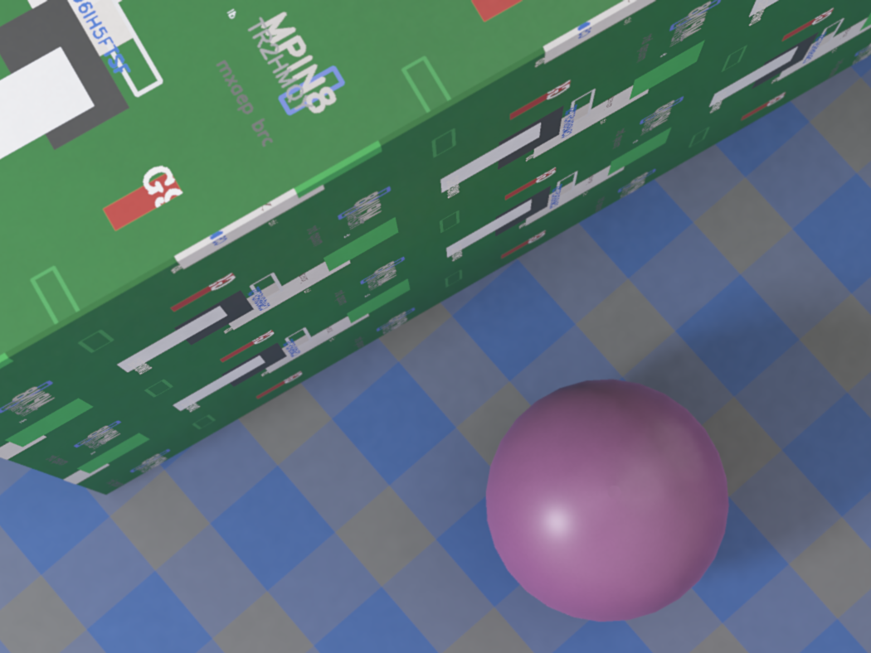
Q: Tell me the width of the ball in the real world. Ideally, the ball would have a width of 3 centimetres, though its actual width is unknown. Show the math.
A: Depth ≈ 46.6 cm
Opposite edges: (487, 507), (726, 493)
Size in the image = √((726 - 487)² + (507 - 493)²) = 239 px
Focal length ≈ 2030 px
Real size = depth · size in the image / focal length = 46.6 · 239 / 2030 = 5.5 cm
